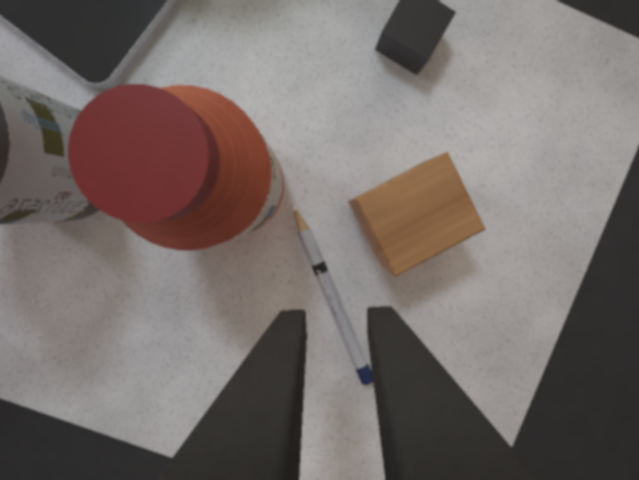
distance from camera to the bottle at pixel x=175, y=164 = 11cm.
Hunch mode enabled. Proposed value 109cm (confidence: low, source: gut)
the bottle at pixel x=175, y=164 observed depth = 11cm.
